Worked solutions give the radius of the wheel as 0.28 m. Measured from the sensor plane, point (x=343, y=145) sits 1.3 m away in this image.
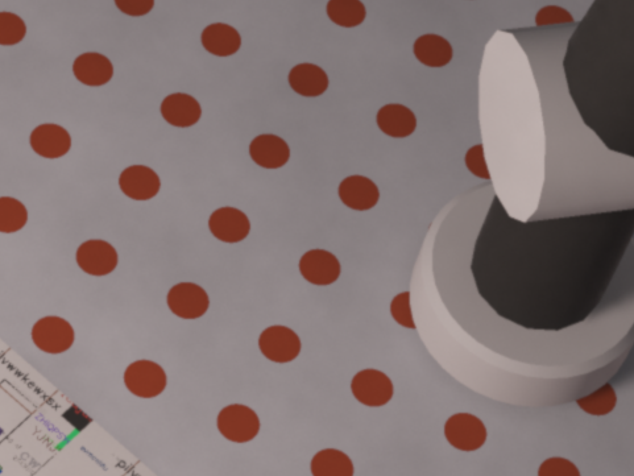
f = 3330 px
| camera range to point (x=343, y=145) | 1.3 m |
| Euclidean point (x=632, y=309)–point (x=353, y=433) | 0.11 m |
